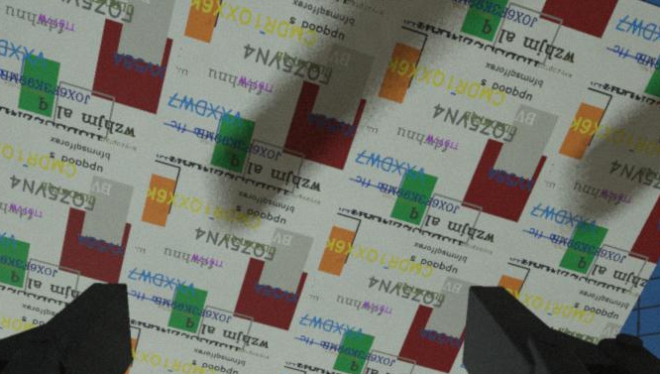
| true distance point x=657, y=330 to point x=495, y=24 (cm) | 10.7 |
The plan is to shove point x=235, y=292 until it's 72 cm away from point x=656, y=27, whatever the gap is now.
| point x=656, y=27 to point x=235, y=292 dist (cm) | 13.3 |
